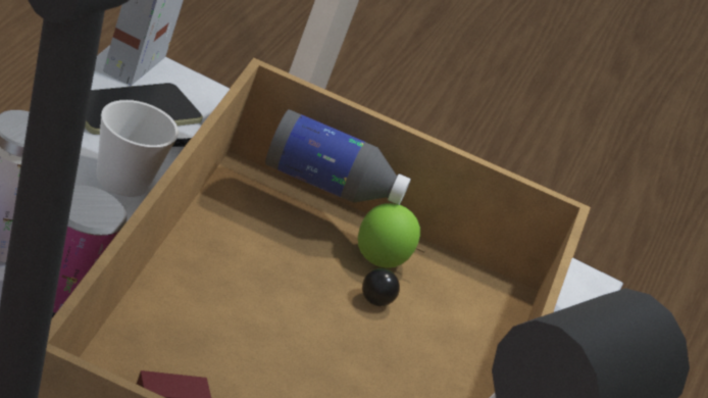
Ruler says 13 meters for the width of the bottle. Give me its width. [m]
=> It looks closer to 0.06 meters, so I'd double-check that 13 meters.
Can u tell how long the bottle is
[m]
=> 0.15 meters
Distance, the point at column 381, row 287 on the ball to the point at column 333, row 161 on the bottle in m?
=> 0.15 meters
